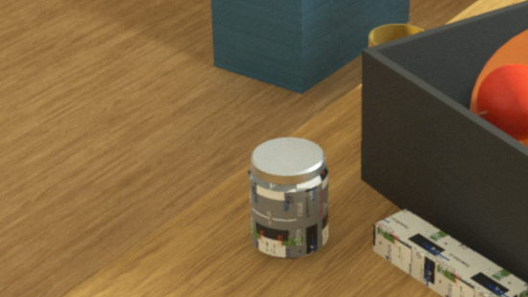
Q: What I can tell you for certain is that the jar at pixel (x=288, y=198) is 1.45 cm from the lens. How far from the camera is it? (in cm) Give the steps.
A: 1.45 cm can't be right, so I'll go by the picture.
Physical span ≈ 8.2 cm
Edges: (249, 198), (327, 198)
Span in the image = 327 - 249 = 78 px
Focal length ≈ 1370 px
Depth = focal length × physical span / span in the image = 1370 × 8.2 / 78 = 144.0 cm
